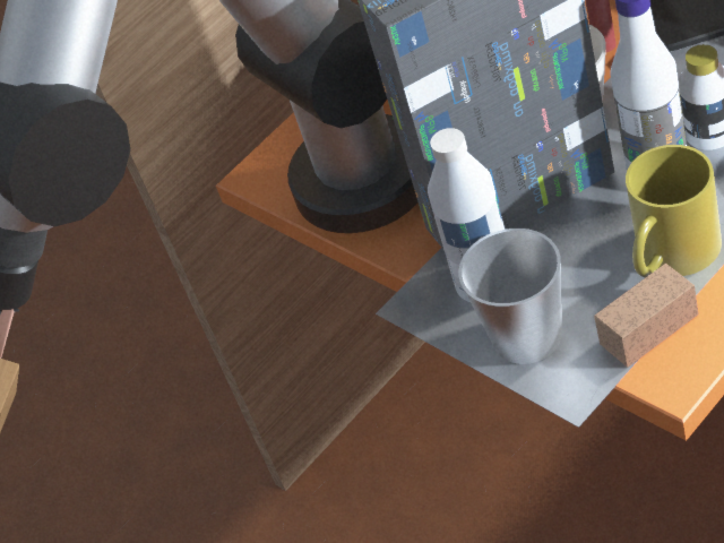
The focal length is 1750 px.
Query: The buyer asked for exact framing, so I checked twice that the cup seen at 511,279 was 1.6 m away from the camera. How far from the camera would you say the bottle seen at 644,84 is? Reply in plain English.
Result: That's 1.58 m.
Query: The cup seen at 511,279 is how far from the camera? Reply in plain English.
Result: That's 1.6 m.
